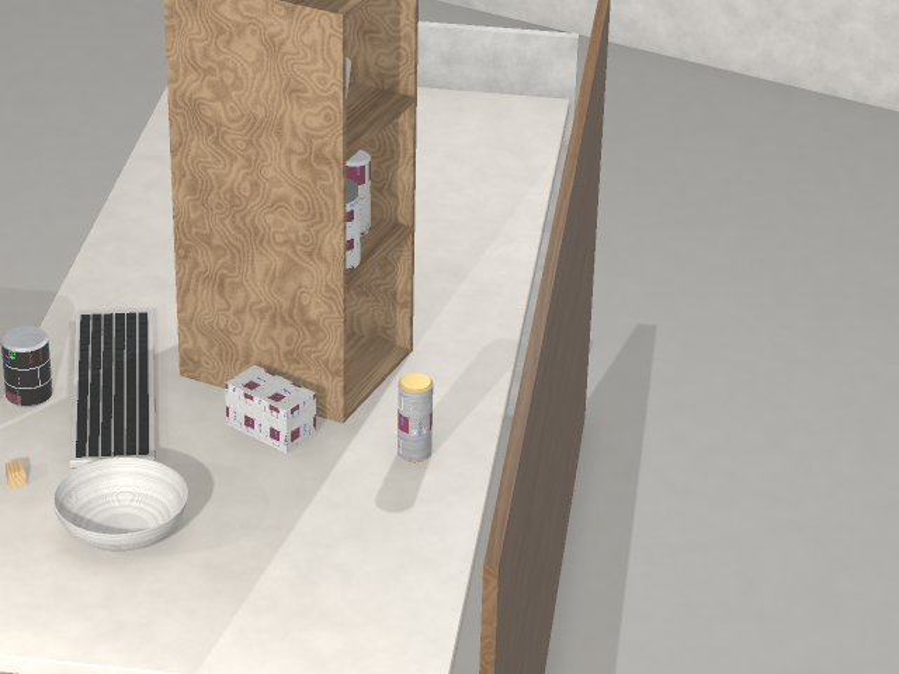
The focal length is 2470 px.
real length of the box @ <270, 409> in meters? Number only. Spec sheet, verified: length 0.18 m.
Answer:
0.18
